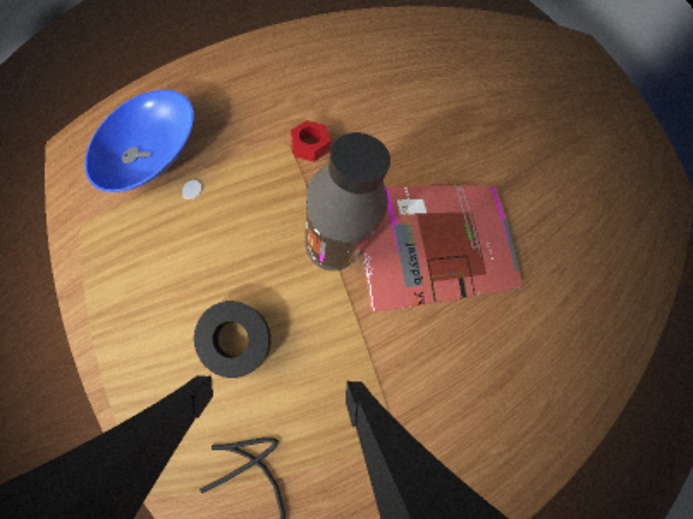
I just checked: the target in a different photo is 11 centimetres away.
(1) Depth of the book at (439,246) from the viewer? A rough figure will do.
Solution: 28 centimetres
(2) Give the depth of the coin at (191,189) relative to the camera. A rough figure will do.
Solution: 27 centimetres
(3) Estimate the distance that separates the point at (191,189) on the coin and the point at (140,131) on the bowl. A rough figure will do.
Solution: 13 centimetres
